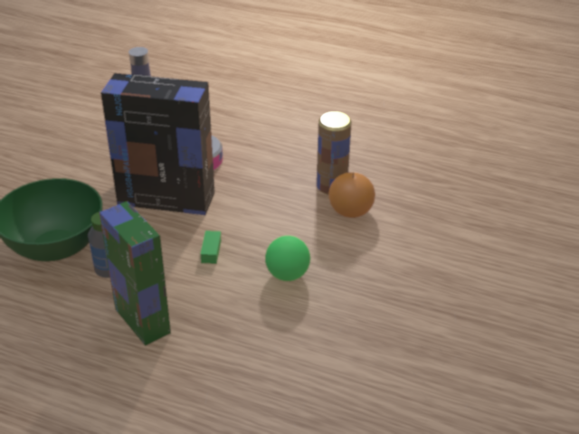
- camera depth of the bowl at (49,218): 1350 millimeters
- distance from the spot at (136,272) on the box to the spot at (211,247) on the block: 230 millimeters
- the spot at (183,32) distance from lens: 1892 millimeters
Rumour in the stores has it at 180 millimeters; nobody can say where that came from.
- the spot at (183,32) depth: 1892 millimeters
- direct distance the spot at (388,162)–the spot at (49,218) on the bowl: 581 millimeters
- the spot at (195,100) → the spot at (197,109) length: 14 millimeters
